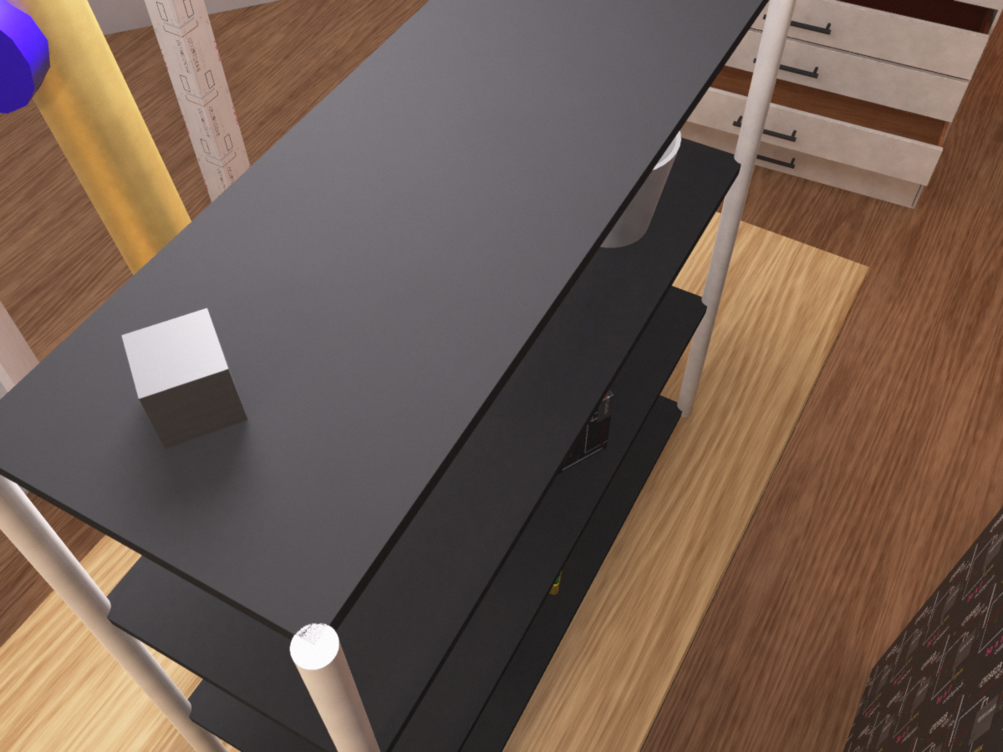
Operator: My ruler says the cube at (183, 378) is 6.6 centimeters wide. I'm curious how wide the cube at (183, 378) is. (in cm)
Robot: That's given as 6.6 centimeters.
